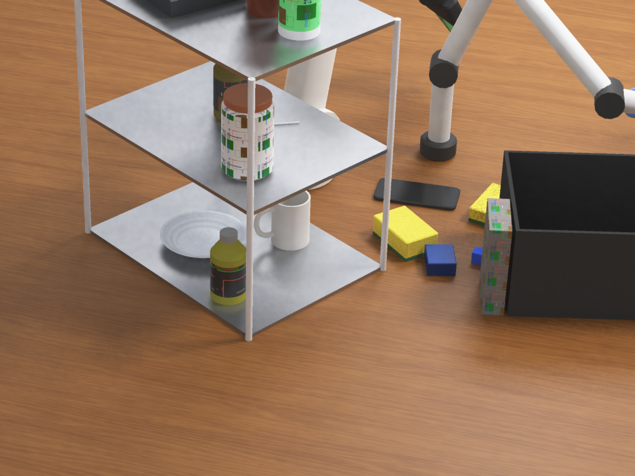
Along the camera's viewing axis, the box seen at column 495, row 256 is 2.99 meters out.
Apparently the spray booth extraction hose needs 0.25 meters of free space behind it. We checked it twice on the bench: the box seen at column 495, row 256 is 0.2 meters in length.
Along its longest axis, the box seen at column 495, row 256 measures 0.2 meters.
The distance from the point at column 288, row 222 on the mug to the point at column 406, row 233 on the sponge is 0.21 meters.
